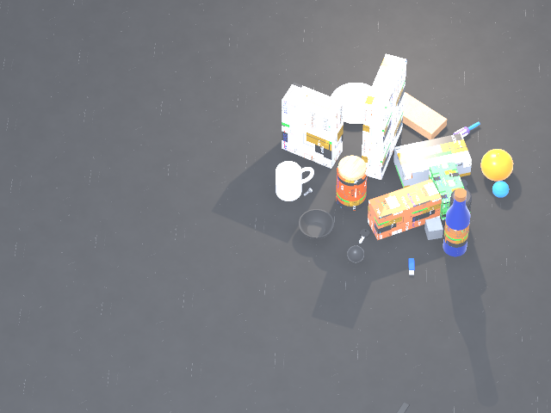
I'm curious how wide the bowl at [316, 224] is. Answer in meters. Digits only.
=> 0.09
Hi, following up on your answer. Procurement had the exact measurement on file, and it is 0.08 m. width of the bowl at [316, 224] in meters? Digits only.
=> 0.08
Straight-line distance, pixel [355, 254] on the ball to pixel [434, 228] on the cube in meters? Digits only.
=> 0.2
